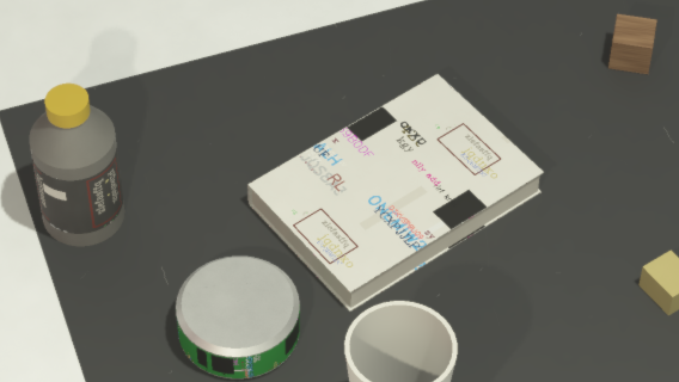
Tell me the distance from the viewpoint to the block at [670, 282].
1.41 meters.

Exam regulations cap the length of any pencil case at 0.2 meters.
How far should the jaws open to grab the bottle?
0.06 meters.

